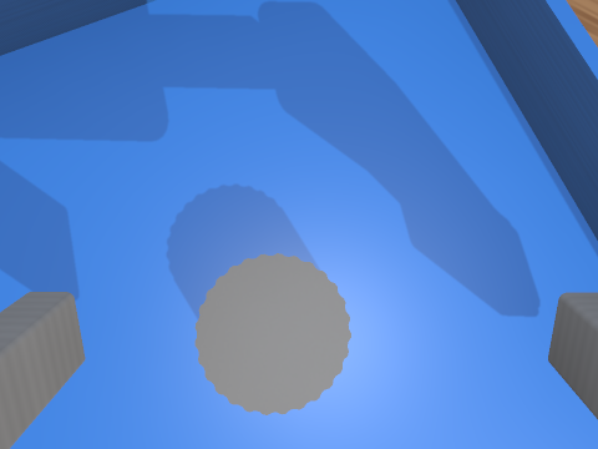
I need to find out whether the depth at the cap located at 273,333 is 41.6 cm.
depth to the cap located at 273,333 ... 9.7 cm
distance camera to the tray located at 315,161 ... 12.9 cm
